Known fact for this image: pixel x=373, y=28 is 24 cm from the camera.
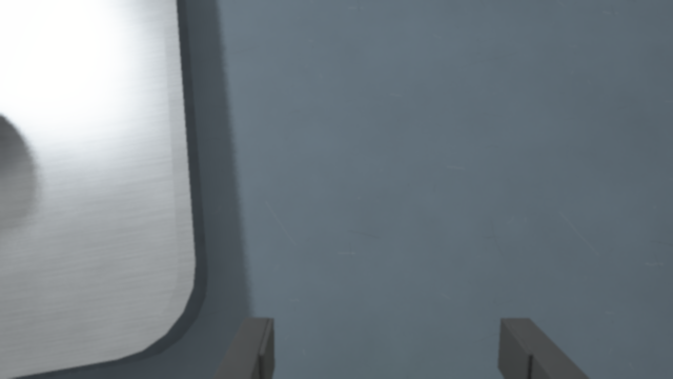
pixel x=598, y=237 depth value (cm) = 20
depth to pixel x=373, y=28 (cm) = 24
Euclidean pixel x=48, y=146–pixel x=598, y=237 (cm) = 23
